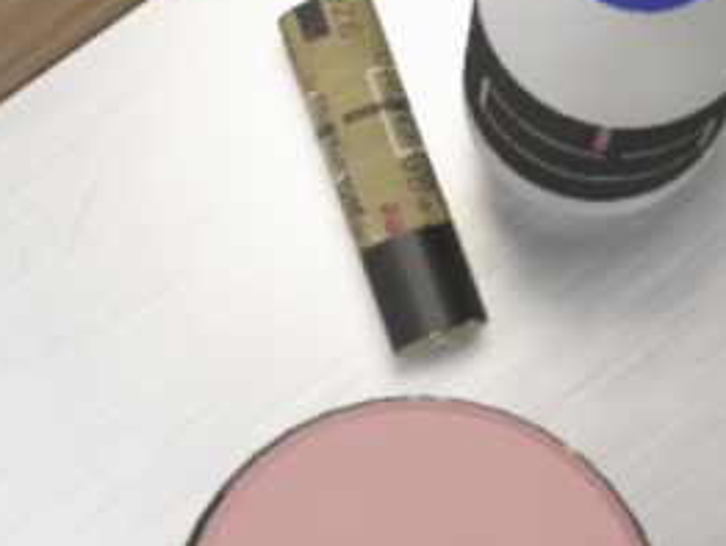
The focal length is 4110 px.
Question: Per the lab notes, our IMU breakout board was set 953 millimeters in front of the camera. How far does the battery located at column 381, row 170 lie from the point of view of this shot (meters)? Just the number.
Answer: 0.728

